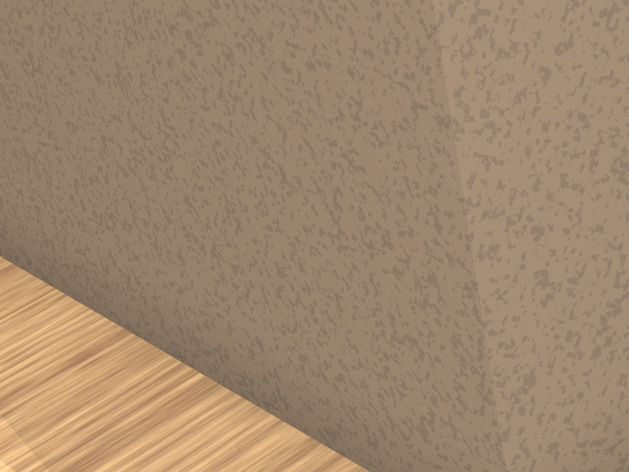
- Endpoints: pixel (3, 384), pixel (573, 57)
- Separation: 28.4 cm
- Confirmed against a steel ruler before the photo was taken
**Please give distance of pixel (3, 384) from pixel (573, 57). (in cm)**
28.4 cm

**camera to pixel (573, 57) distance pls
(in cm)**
~55.2 cm

